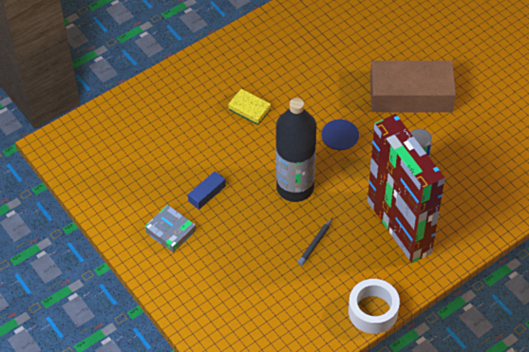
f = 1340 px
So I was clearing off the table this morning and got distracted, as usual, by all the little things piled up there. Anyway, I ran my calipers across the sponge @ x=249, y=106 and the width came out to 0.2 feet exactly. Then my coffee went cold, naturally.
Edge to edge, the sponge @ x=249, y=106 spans 0.2 feet.
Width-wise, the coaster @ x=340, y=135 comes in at 0.3 feet.
